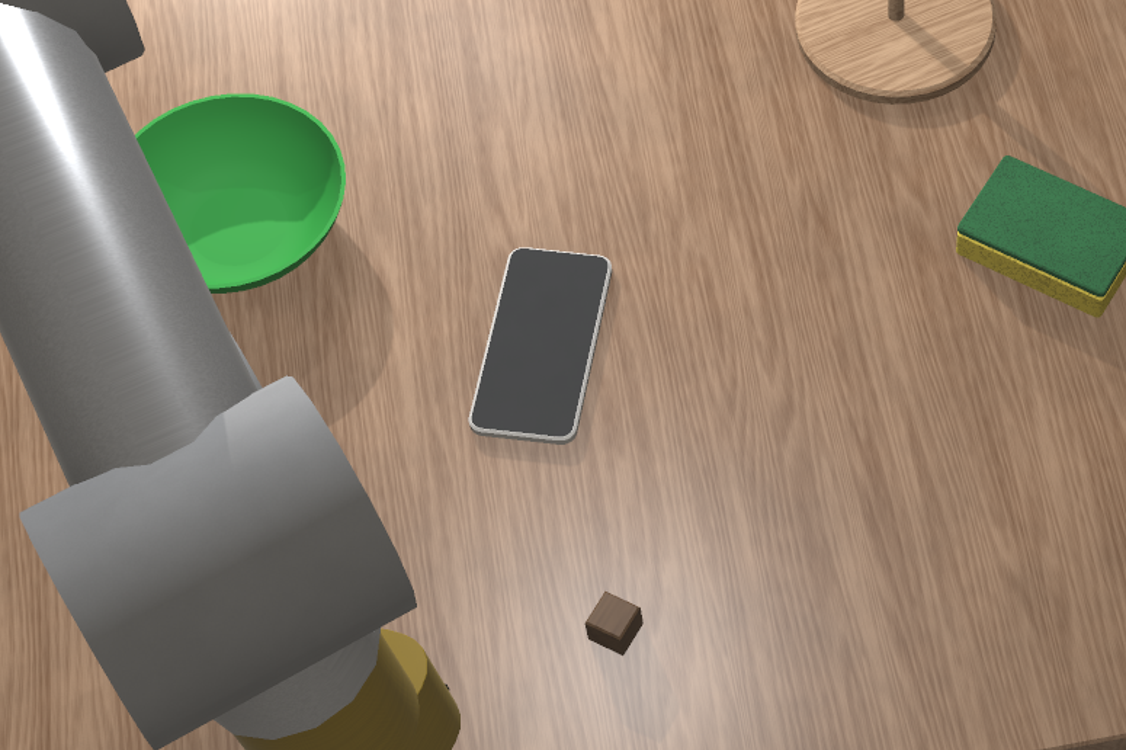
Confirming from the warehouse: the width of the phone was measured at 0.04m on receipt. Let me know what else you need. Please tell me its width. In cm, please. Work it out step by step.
Physical span = 4.0 cm, as given
So the width is 4.0 cm.
